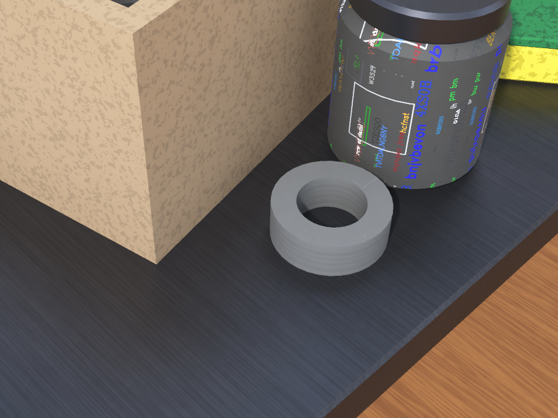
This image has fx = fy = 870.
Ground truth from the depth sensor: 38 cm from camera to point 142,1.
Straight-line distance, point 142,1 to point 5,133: 14 cm.
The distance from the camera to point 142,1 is 38 cm.
